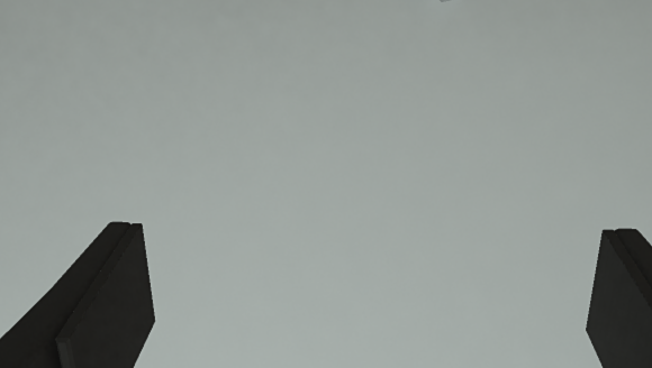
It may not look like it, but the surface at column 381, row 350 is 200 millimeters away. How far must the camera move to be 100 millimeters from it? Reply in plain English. It works out to 100 millimeters.
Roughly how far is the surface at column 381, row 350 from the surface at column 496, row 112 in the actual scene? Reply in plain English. It comes to 74 millimeters.
